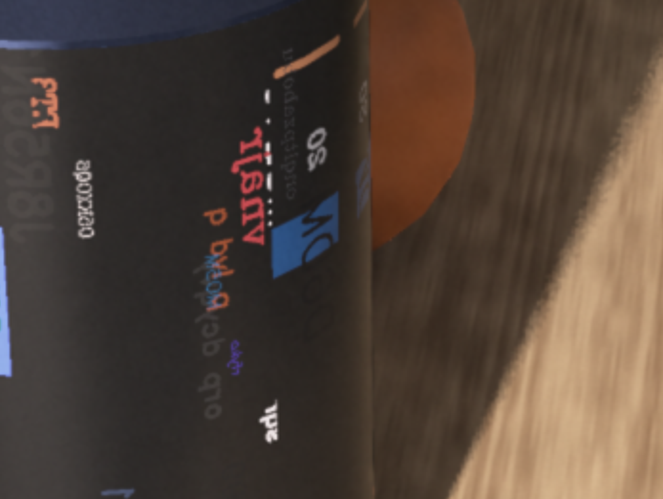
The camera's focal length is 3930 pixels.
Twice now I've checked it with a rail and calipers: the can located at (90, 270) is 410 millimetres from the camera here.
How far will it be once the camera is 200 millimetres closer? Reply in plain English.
That would be 210 millimetres.
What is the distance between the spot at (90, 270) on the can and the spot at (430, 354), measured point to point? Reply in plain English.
I get 124 millimetres.
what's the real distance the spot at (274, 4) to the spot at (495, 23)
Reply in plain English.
I get 221 millimetres.
